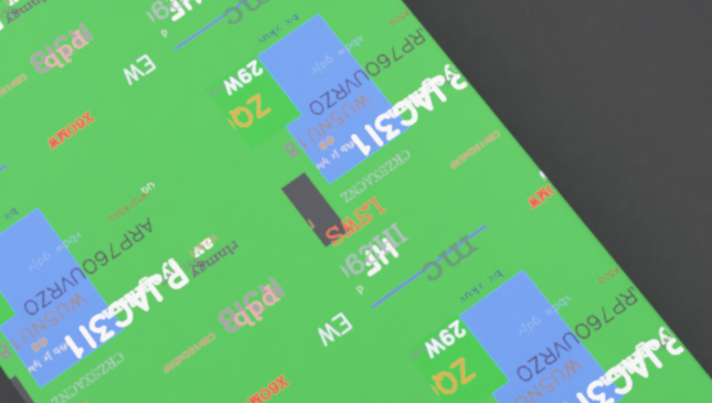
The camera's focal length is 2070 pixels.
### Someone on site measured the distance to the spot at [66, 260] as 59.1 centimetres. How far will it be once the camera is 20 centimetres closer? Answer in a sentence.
It works out to 39.1 centimetres.

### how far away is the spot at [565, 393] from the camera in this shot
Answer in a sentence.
It's 56.4 centimetres away.

